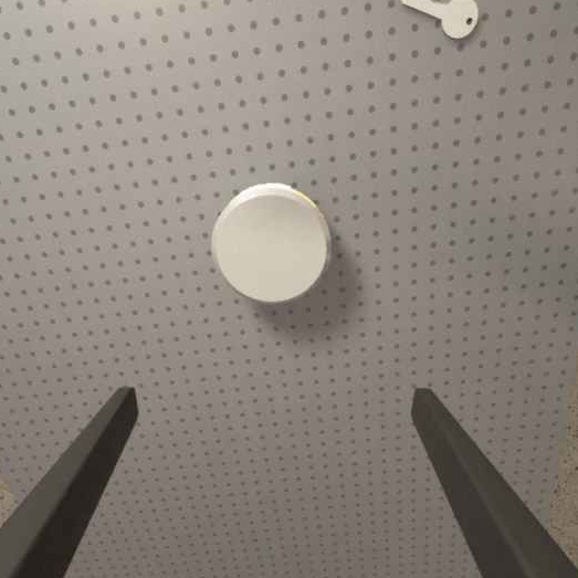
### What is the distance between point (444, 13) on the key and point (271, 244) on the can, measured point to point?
181 millimeters.

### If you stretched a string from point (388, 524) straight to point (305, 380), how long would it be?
210 millimeters.

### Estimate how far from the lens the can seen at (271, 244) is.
260 millimeters.

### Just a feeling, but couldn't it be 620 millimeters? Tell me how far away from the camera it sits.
260 millimeters.

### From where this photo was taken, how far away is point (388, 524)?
413 millimeters.

